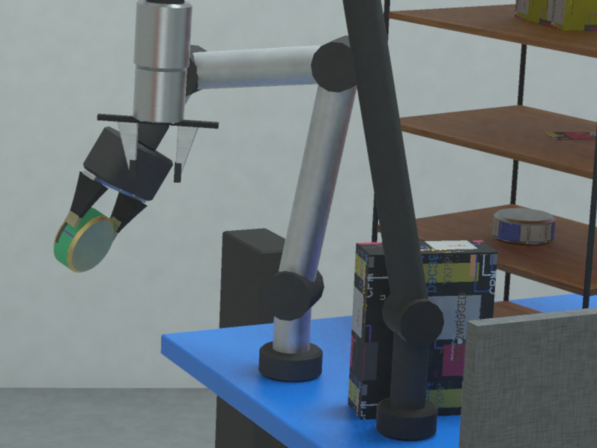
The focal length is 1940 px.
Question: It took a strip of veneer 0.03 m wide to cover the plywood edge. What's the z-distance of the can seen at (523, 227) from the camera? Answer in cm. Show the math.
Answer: True size: about 8.3 cm
Opposite edges: (493, 226), (554, 226)
Apparent size = 554 - 493 = 61 px
Distance = focal length * true size / apparent size = 1940 * 8.3 / 61 = 264.0 cm
